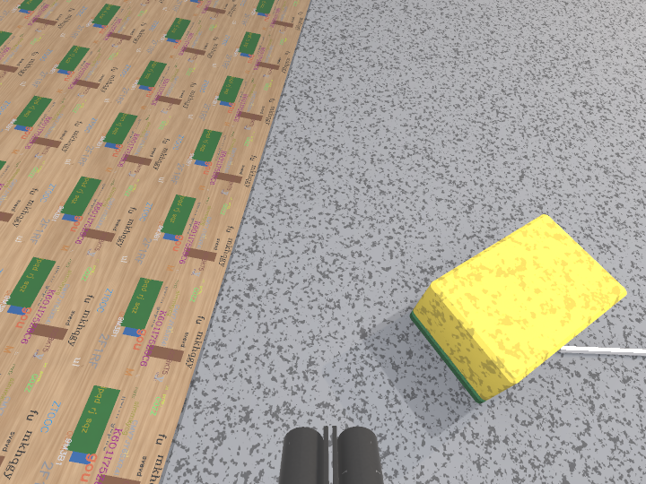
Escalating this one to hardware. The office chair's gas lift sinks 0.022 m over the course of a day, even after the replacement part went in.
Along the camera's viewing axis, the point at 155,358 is 1.039 m out.
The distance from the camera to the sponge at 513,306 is 0.21 m.
